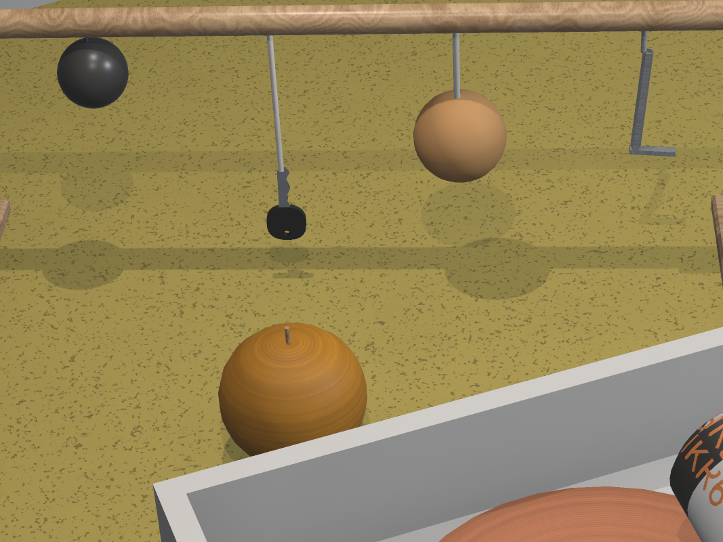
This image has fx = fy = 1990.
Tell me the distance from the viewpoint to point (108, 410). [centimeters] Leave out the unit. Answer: 118.8
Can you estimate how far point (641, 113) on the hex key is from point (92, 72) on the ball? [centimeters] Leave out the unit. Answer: 32.8
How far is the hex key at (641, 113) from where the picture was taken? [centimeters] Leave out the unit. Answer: 118.9
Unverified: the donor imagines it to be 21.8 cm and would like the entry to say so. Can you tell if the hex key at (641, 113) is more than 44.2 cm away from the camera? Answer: Yes
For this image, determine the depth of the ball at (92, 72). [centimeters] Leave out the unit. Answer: 117.7
